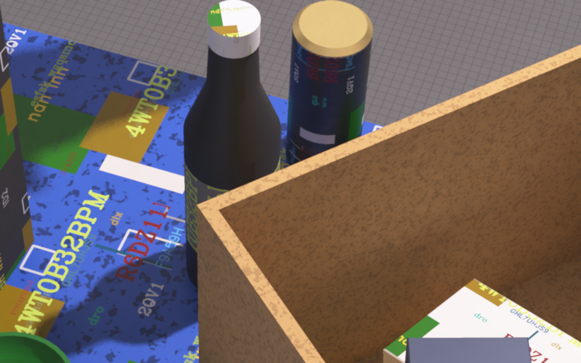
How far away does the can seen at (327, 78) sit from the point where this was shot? Roughly 39.6 inches from the viewpoint.
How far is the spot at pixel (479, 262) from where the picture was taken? I'd estimate 38.7 inches.
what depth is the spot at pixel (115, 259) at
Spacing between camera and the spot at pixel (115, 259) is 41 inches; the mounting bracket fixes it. It's 41 inches away.
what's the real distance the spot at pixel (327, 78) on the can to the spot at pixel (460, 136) It comes to 6.5 inches.
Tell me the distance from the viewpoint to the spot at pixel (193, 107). The camera is 36.4 inches from the spot at pixel (193, 107).
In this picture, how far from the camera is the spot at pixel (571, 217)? 39.7 inches.
